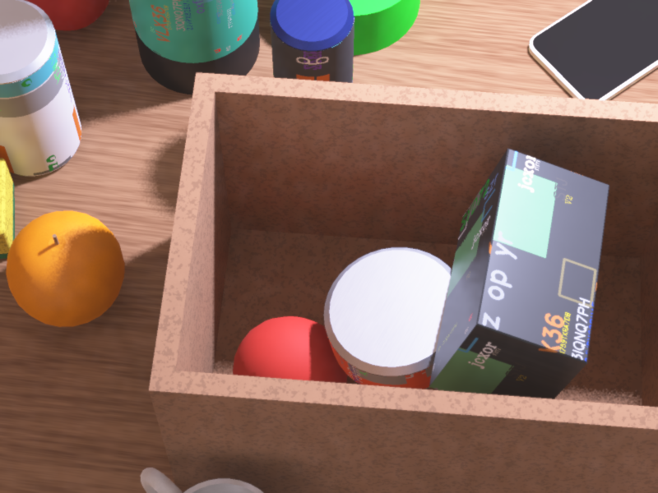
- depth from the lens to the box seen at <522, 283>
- 31.3 in
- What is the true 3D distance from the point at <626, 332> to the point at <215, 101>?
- 12.4 in
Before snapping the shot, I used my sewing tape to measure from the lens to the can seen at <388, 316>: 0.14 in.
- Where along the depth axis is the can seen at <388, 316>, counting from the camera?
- Roughly 34.3 in. The 0.14 in figure must have the wrong number or unit.
